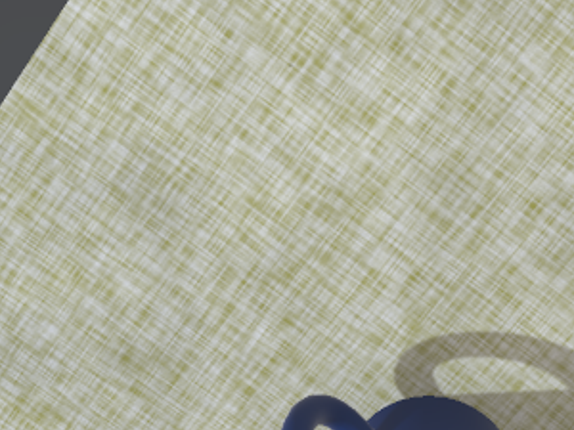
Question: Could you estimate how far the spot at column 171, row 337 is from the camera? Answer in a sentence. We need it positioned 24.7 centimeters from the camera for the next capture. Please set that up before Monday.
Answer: The camera is separated from the spot at column 171, row 337 by 30.5 centimeters.

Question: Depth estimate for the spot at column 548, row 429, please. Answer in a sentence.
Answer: Relative to the camera, the spot at column 548, row 429 sits at a depth of 28.9 centimeters.

